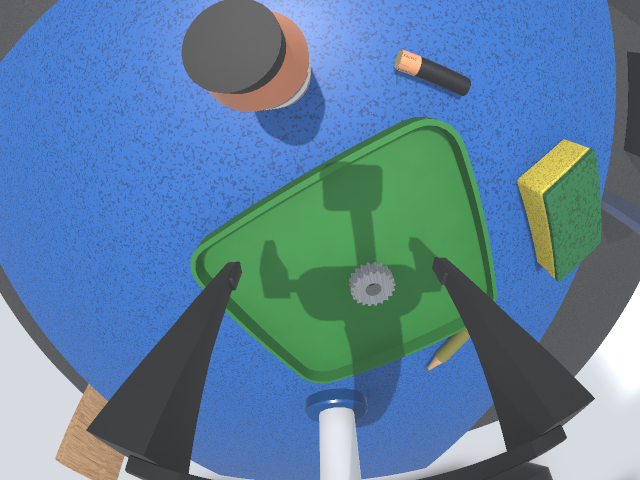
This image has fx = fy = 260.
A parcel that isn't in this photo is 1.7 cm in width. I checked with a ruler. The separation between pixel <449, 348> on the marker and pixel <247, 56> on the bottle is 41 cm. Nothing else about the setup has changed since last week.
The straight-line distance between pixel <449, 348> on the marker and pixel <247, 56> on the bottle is 41 cm.
